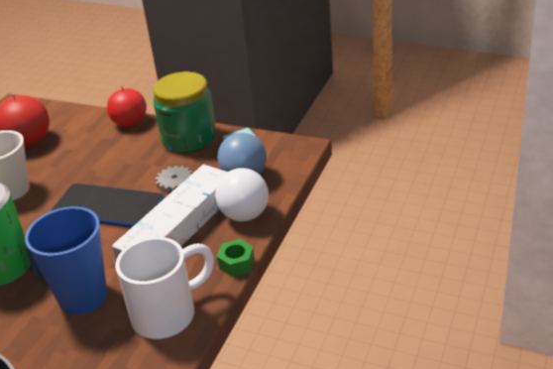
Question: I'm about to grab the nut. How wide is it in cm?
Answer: The nut: about 4.2 centimeters.

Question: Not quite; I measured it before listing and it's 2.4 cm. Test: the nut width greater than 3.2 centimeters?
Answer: No

